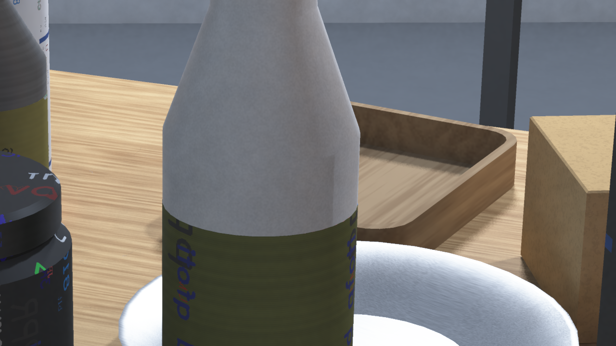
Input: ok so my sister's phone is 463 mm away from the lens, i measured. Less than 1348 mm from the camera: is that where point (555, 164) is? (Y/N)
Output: Y.
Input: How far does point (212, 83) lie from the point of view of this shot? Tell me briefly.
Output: It's about 573 mm away.
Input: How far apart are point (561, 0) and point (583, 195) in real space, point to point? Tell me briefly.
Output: I'd say 3525 mm.
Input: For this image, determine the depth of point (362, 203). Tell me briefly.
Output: It's about 920 mm away.
